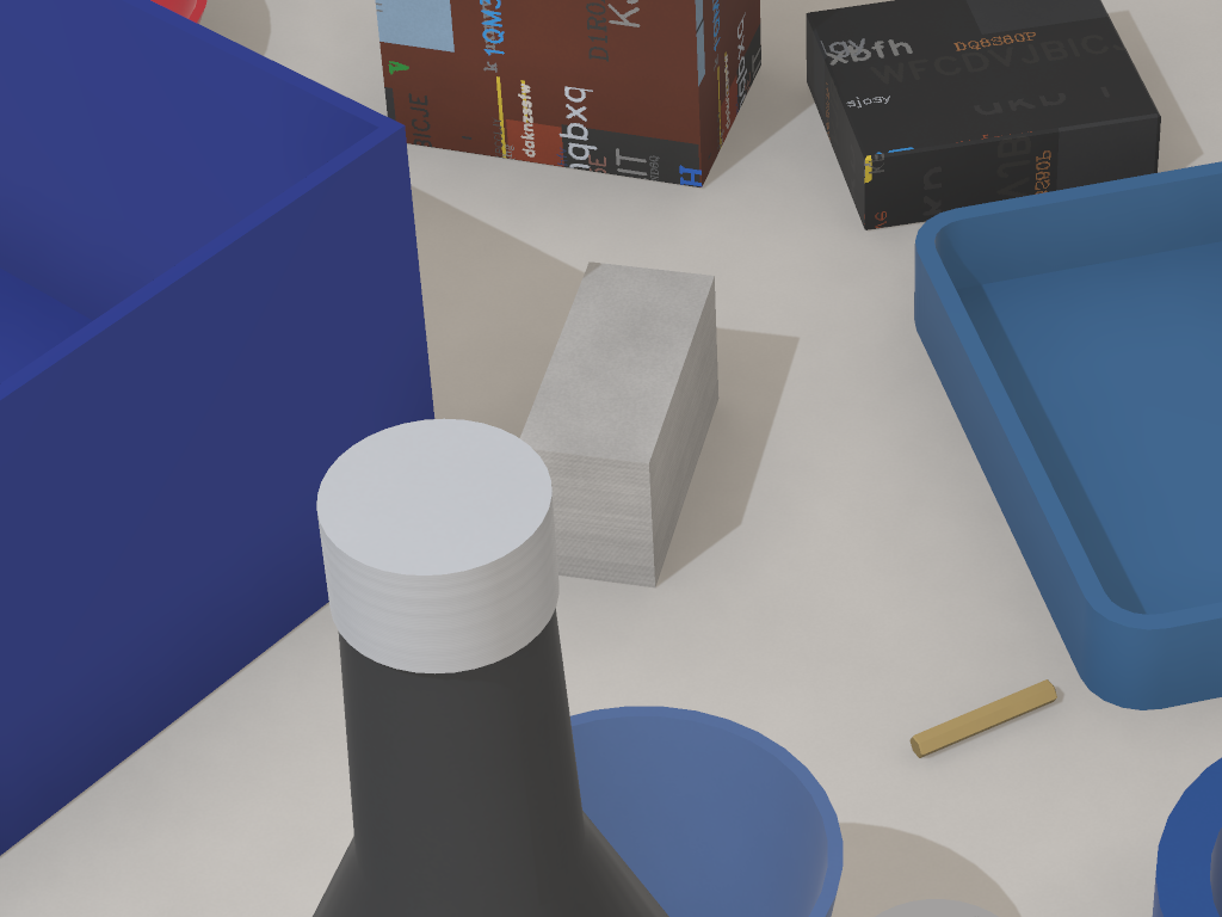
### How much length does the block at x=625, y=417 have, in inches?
3.3

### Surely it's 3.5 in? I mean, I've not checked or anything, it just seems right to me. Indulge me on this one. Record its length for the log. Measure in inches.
3.3

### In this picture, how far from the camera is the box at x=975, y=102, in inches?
38.9

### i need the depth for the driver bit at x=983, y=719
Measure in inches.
32.9

